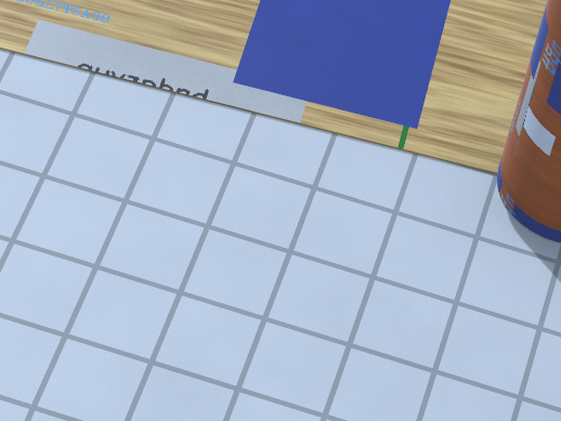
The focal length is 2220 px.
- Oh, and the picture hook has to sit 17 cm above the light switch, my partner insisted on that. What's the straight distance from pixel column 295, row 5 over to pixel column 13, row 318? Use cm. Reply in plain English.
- The 3D distance between pixel column 295, row 5 and pixel column 13, row 318 comes to 17.9 cm.
